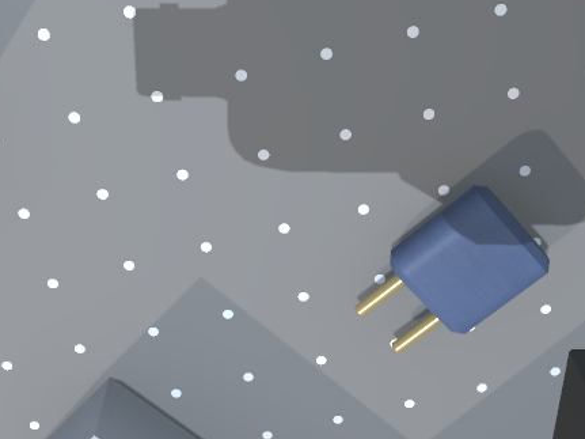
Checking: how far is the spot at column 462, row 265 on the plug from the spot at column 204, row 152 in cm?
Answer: A straight line from the spot at column 462, row 265 on the plug to the spot at column 204, row 152 would be 8.6 cm long.
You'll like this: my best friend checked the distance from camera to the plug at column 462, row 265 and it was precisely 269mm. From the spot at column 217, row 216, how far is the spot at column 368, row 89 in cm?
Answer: The direct distance between the spot at column 217, row 216 and the spot at column 368, row 89 works out to 6.2 cm.
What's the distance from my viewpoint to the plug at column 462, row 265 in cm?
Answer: Along the camera's viewing axis, the plug at column 462, row 265 is 26.9 cm out.
